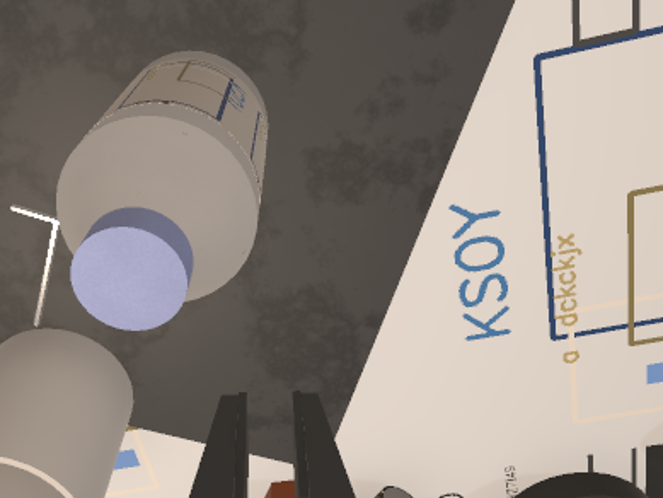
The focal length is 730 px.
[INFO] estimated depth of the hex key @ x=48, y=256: 32.9 centimetres.
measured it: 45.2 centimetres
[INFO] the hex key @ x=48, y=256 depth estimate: 45.2 centimetres.
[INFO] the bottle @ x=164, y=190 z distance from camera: 27.1 centimetres.
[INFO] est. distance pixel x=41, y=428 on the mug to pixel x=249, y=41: 24.4 centimetres.
